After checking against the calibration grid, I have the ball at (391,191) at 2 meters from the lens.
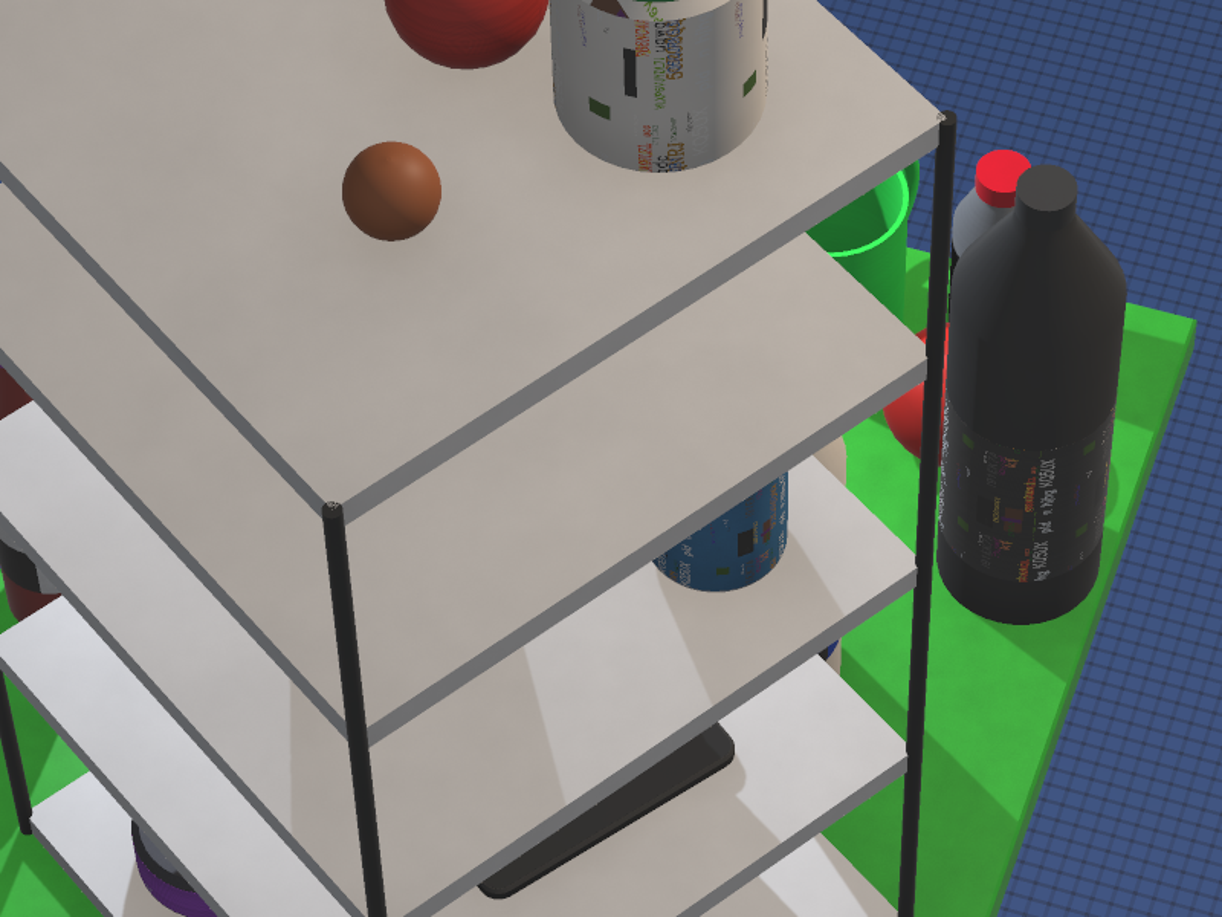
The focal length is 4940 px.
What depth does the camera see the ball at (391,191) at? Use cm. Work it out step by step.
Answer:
Depth ≈ 200.0 cm (given)
There's nothing to calculate: the depth is 200.0 cm.
